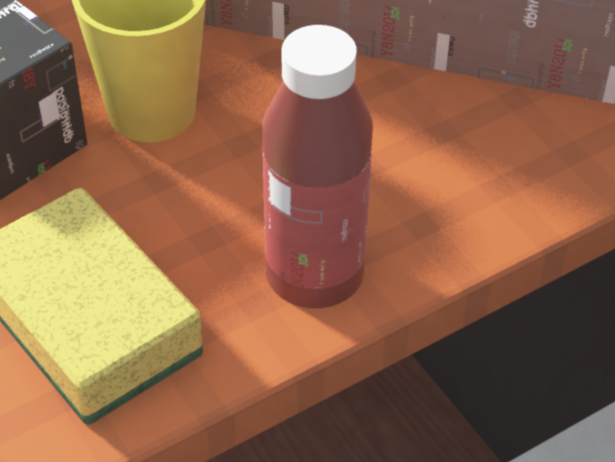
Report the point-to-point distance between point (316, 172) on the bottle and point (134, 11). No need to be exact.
19 cm

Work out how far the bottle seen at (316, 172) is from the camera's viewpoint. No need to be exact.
59 cm

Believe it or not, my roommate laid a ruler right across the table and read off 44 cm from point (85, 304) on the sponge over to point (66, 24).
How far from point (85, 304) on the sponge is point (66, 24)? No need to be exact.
44 cm

